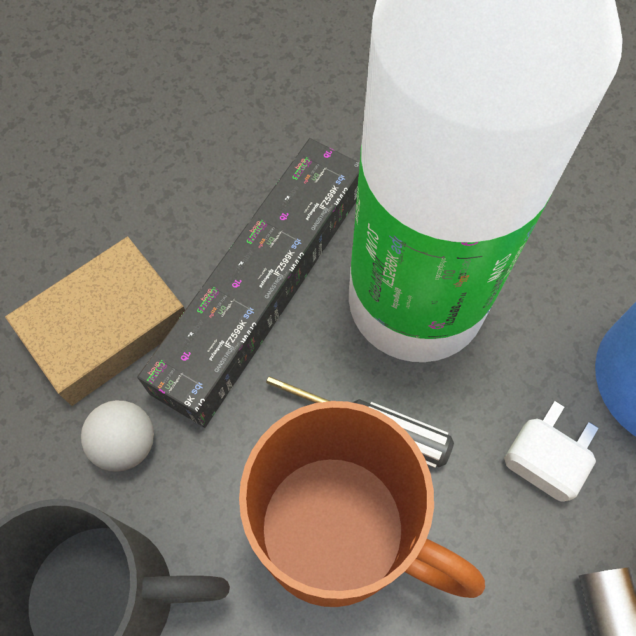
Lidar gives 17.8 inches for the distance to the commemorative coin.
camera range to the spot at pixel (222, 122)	21 inches.
